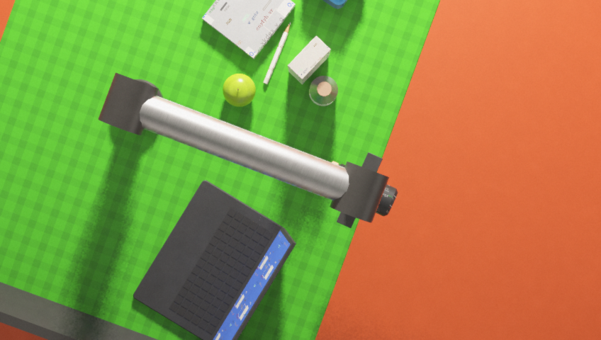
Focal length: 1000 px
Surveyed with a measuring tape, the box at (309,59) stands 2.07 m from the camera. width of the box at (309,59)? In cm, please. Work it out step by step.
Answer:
Depth = 207.0 cm (given)
Endpoints: (300, 51), (317, 67)
Span in pixels = √((317 - 300)² + (67 - 51)²) = 23 px
Physical span = depth · span in pixels / focal length = 207.0 · 23 / 1000 = 4.8 cm
